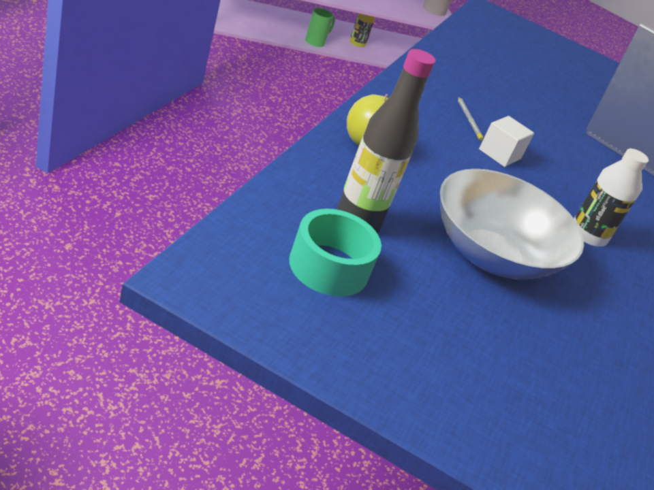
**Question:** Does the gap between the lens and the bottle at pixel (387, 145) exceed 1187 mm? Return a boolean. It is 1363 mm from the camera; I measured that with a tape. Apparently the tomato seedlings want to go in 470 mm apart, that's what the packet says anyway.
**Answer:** True

